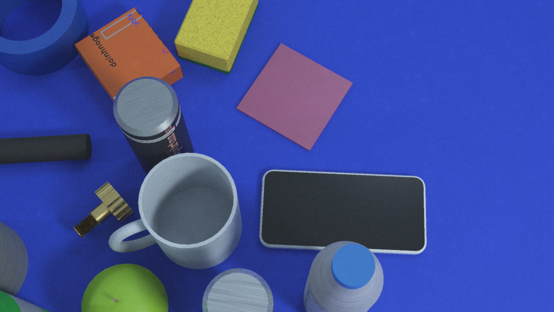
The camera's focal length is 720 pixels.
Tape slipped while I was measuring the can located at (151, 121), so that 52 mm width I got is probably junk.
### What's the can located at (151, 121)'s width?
50 mm

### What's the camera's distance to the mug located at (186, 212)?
687 mm

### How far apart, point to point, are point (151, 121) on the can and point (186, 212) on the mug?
137 mm

